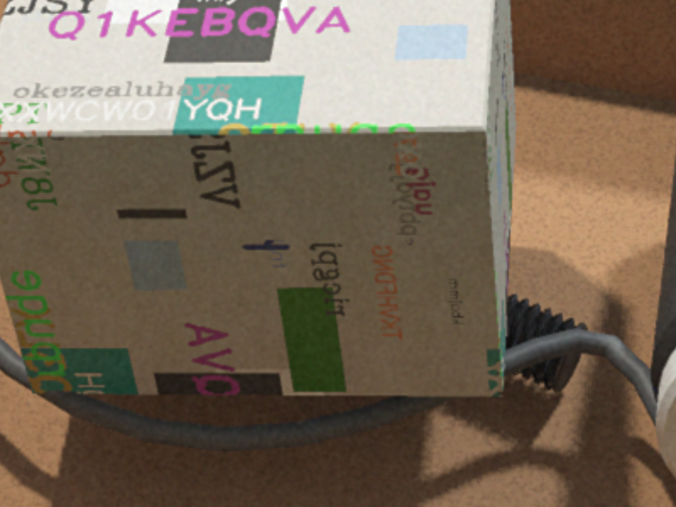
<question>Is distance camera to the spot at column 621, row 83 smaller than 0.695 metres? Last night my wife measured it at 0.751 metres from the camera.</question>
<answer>no</answer>
